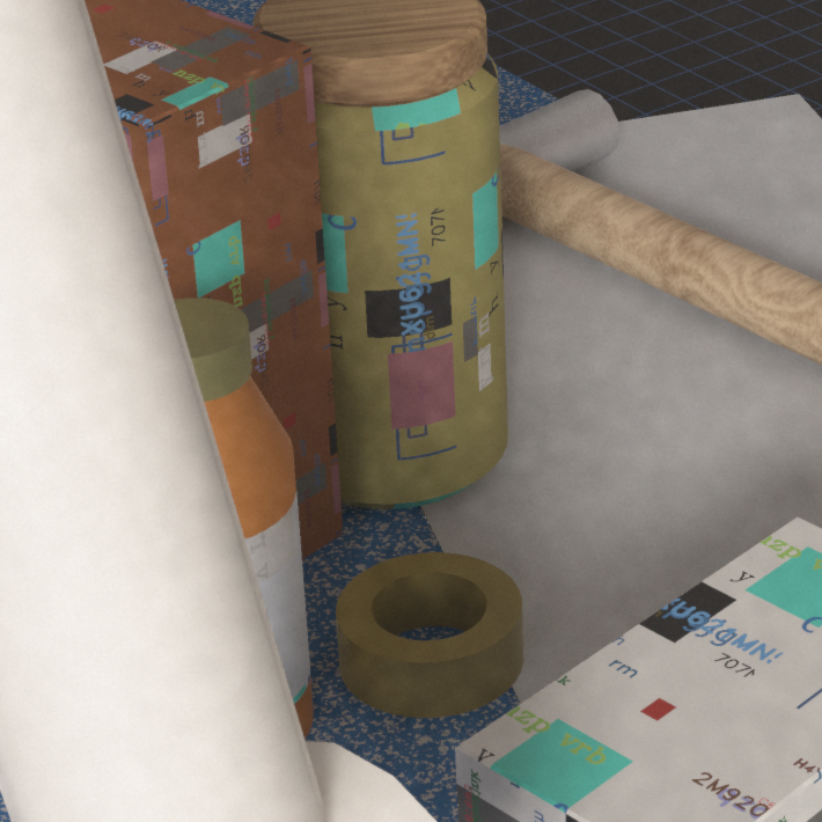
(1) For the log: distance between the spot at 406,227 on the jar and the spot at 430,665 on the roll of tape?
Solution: About 0.127 m apart.
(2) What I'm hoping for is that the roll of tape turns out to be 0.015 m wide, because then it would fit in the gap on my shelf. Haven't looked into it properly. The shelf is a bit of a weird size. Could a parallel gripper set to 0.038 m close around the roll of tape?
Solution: No.
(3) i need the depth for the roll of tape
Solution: 0.752 m, roughly.
